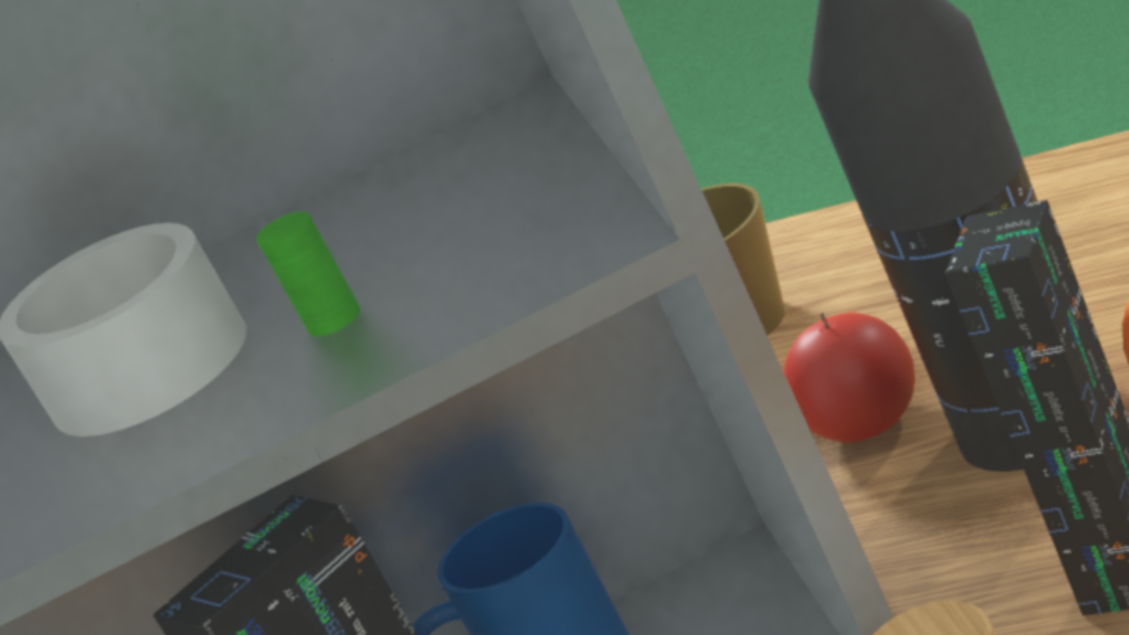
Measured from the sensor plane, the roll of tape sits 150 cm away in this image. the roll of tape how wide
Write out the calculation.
Depth = 150.0 cm (from the question)
Edge pixels: (30, 384), (217, 275)
Size in pixels = √((217 − 30)² + (384 − 275)²) = 216 px
Focal length ≈ 2670 px
Physical size = depth × size in pixels ÷ focal length = 150.0 × 216 ÷ 2670 = 12.1 cm
